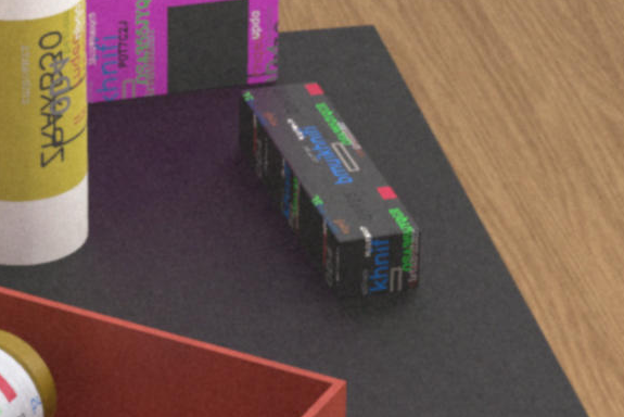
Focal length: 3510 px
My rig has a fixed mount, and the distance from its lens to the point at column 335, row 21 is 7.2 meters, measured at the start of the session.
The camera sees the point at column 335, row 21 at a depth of 7.2 meters.
